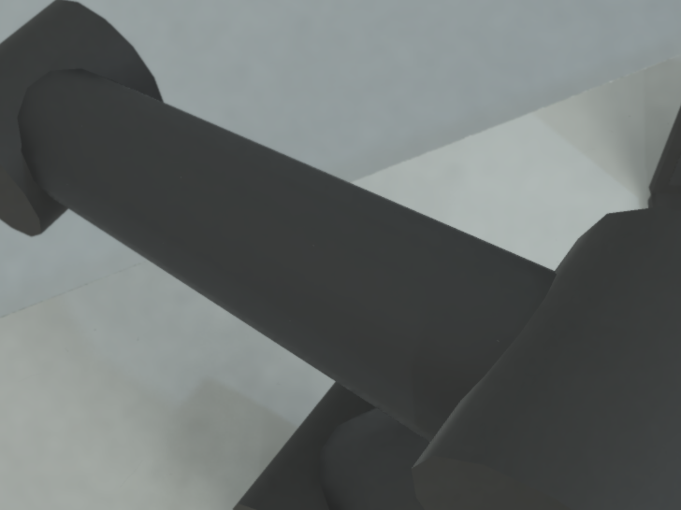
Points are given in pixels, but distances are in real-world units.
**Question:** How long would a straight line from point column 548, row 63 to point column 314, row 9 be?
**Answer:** 435 millimetres.

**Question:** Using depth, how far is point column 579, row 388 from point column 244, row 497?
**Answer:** 246 millimetres.

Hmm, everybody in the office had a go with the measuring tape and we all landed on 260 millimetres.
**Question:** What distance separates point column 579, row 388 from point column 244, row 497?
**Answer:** 260 millimetres.

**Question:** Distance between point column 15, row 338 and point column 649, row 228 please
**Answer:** 492 millimetres.

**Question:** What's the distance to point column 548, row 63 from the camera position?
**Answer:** 1823 millimetres.

